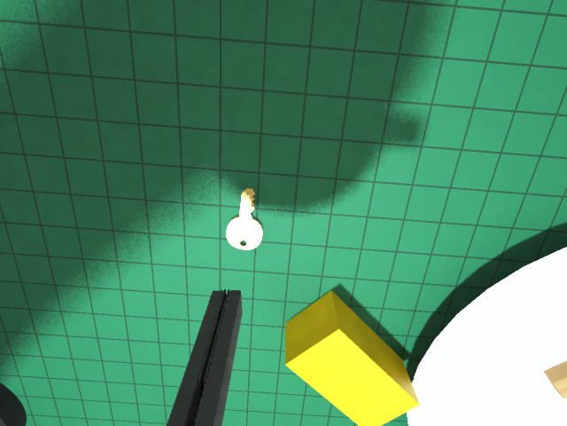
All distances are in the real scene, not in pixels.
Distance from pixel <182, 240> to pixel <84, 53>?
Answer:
Approximately 4.4 inches.
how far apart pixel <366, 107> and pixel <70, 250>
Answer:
Approximately 7.8 inches.
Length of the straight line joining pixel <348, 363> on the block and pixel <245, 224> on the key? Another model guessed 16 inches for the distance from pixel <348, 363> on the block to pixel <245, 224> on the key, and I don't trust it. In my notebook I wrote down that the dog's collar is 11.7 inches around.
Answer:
Approximately 4 inches.
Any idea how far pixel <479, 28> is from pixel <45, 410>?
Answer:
Approximately 15.5 inches.
